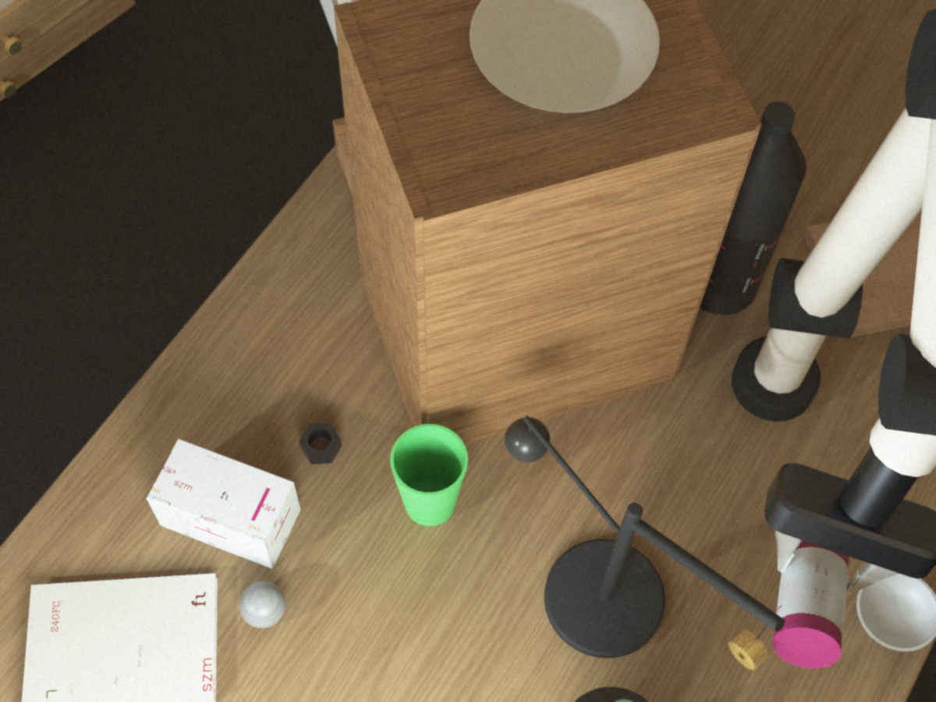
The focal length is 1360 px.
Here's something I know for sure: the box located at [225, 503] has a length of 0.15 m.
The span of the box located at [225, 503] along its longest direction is 0.15 m.
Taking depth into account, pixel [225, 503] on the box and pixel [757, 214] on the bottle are 0.63 m apart.
